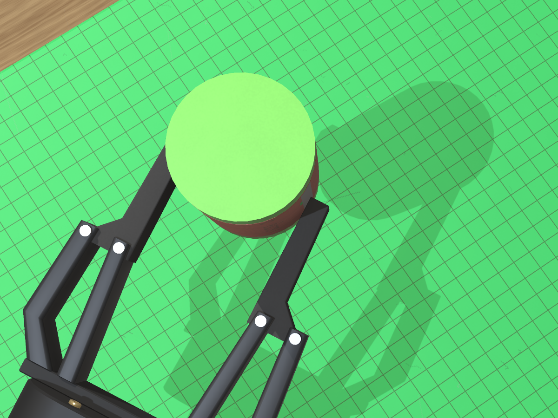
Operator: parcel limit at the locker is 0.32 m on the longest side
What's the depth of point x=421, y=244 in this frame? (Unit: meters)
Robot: around 0.729 m
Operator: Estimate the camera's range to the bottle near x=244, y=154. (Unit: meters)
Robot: around 0.447 m
